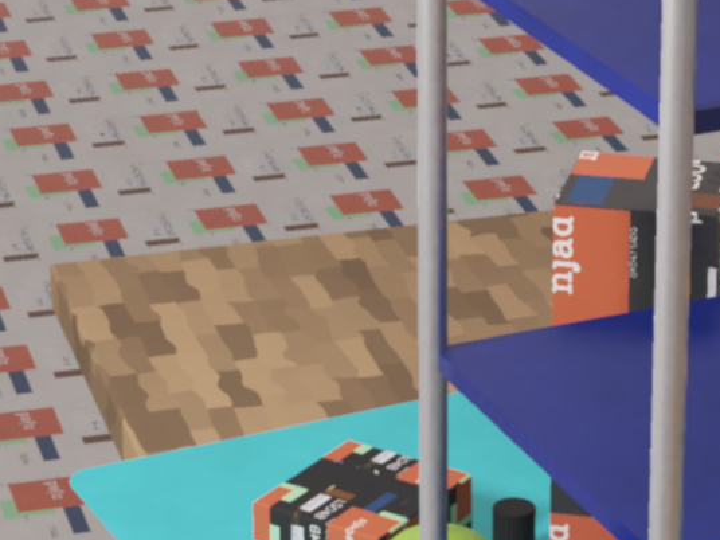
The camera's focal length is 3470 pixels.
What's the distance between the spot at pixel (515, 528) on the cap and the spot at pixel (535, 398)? Around 0.25 meters.
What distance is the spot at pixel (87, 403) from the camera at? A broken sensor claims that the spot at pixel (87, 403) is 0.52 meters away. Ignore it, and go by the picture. Around 3.85 meters.
